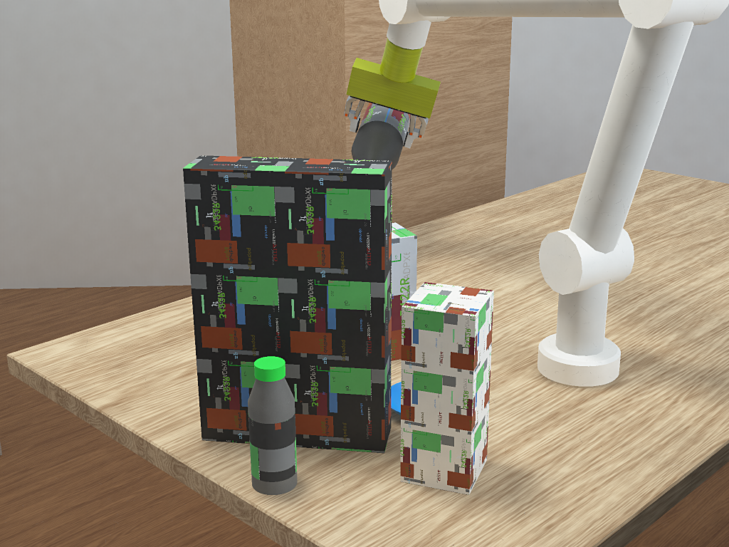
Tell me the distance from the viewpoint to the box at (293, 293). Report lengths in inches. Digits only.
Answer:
39.5
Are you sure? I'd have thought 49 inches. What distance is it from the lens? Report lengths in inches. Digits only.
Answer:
39.5
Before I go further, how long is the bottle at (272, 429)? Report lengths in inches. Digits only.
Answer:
5.5
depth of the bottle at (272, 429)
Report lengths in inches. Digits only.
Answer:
37.4
